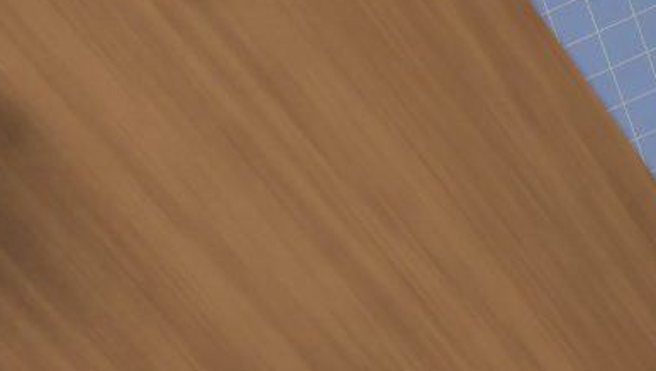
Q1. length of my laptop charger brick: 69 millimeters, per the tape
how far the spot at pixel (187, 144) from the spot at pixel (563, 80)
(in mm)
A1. 130

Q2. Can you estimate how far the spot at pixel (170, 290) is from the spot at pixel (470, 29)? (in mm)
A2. 137

